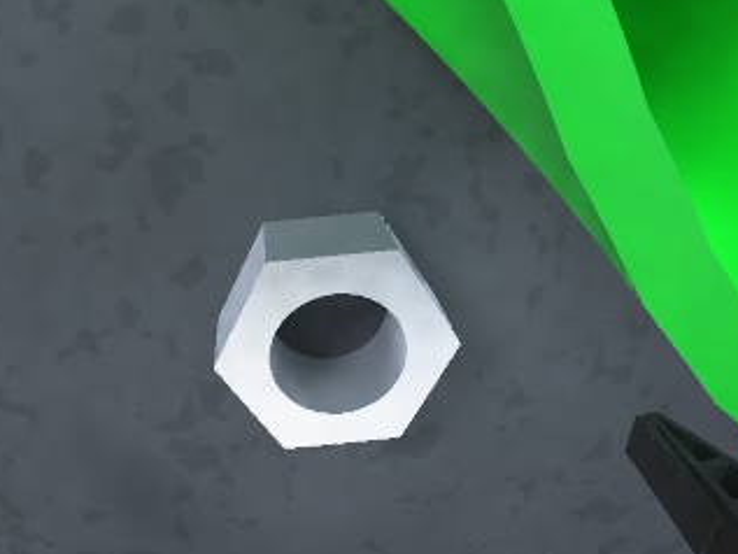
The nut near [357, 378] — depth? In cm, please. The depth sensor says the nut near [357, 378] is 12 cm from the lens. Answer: 12
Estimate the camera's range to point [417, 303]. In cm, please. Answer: 10.6
